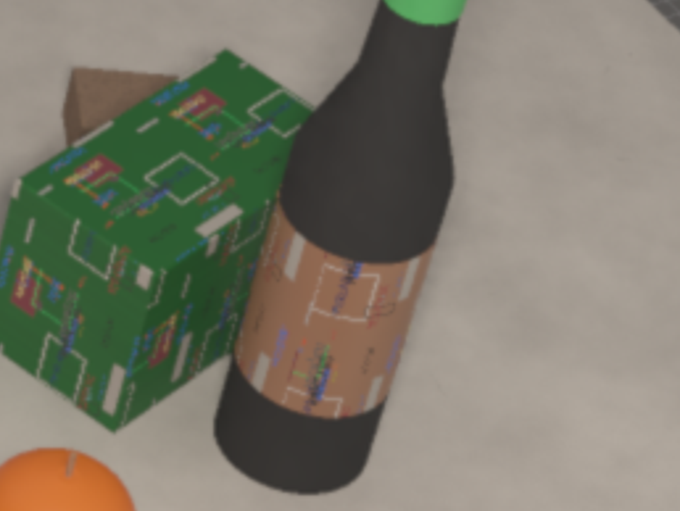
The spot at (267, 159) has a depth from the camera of 1.93 m.
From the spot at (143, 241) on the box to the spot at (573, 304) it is 0.23 m.
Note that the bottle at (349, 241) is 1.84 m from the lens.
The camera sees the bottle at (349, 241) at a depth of 1.84 m.
